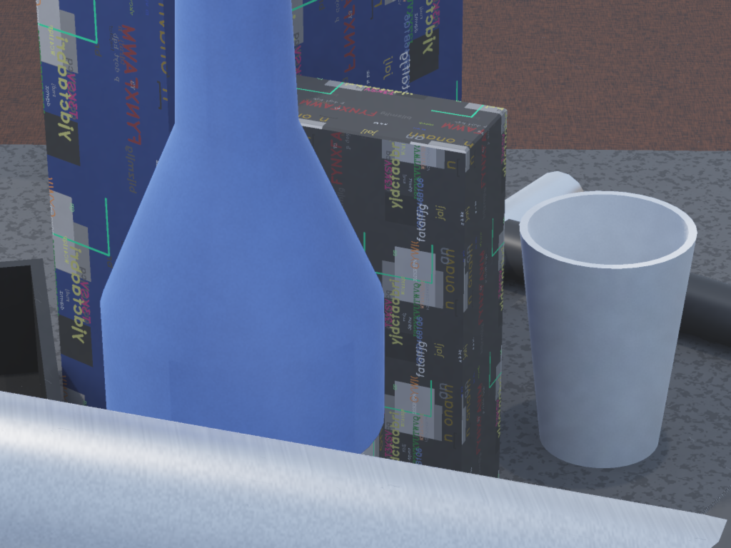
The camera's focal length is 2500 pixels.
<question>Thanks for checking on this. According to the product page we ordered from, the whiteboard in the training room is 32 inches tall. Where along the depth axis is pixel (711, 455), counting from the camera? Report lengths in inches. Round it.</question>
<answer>Approx. 37 inches</answer>
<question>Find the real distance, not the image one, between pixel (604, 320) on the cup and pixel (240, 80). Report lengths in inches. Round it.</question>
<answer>Approx. 12 inches</answer>
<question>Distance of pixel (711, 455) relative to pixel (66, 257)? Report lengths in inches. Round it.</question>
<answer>Approx. 10 inches</answer>
